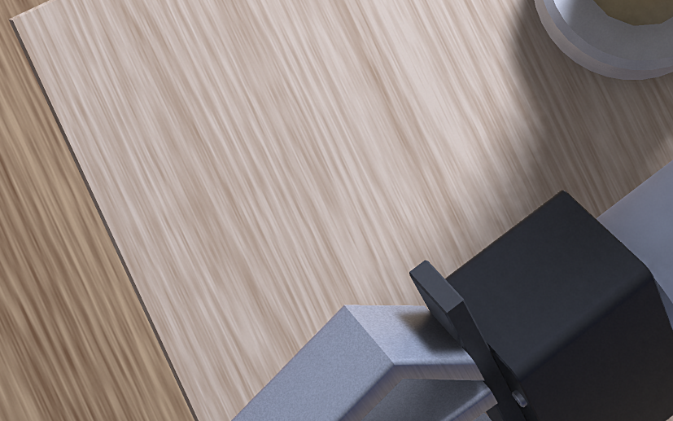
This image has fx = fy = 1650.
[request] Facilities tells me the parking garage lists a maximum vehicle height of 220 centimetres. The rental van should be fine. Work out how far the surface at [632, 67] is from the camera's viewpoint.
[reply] Estimated at 79.8 centimetres.
